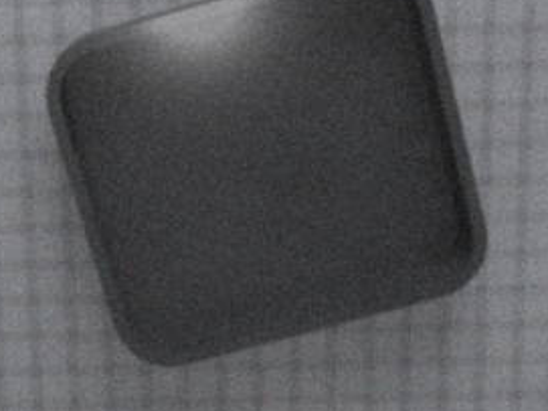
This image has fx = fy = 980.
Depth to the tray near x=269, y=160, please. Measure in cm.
roughly 33 cm
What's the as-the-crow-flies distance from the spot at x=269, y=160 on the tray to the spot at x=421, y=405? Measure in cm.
roughly 10 cm
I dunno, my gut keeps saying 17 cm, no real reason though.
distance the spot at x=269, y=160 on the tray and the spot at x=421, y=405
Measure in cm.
roughly 10 cm
